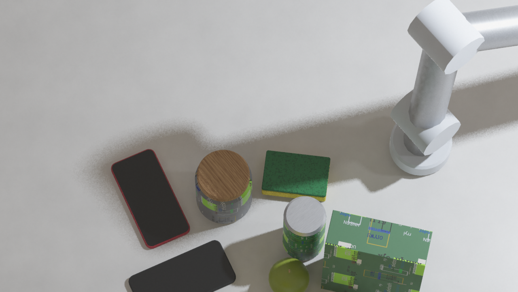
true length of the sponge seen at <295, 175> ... 0.1 metres
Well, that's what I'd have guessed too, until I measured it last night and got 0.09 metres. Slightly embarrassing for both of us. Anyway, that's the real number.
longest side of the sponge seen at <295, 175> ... 0.09 metres
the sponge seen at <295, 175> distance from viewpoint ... 2.95 metres
